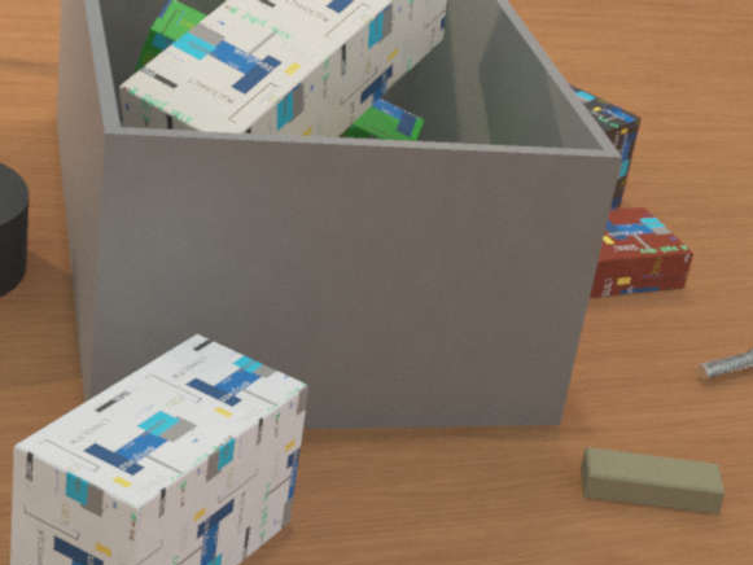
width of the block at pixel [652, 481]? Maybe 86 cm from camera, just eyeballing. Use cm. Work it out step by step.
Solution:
Distance ≈ 86.6 cm
Edge pixels: (649, 504), (655, 456)
Apparent size = sqrt((655 - 649)^2 + (504 - 456)^2) = 48 px
Focal length ≈ 1600 px
Actual size = distance * apparent size / focal length = 86.6 * 48 / 1600 = 2.6 cm
